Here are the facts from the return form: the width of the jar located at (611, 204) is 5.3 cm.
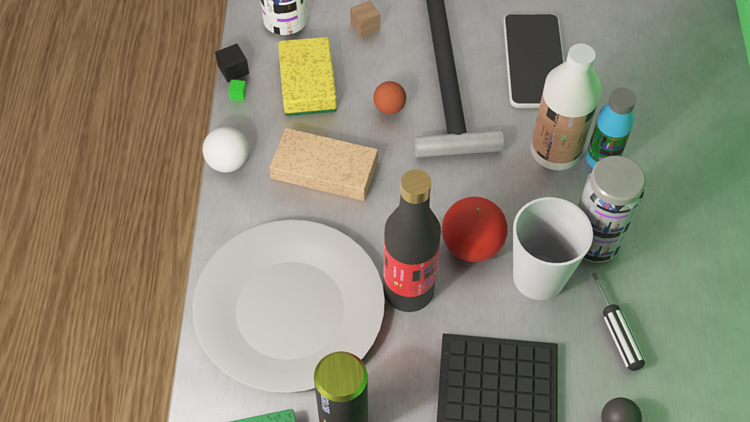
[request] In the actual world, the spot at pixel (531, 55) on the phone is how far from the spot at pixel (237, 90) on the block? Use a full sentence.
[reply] From the spot at pixel (531, 55) on the phone to the spot at pixel (237, 90) on the block it is 34.4 cm.
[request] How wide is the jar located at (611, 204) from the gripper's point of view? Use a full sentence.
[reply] The jar located at (611, 204) has a width of 5.3 cm.
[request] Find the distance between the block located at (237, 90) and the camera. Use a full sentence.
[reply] The depth of the block located at (237, 90) is 113.9 cm.
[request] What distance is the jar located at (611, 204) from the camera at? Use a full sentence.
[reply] The camera sees the jar located at (611, 204) at a depth of 94.6 cm.
